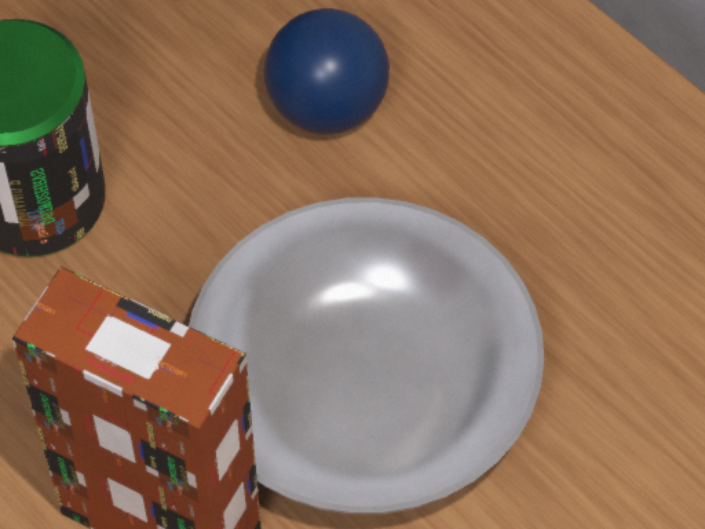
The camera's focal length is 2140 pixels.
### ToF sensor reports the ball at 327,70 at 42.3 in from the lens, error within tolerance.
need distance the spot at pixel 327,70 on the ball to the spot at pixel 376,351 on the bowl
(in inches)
I get 5.6 in.

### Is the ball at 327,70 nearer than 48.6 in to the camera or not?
Yes

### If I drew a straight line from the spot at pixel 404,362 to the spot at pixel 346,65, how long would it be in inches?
I get 6 in.

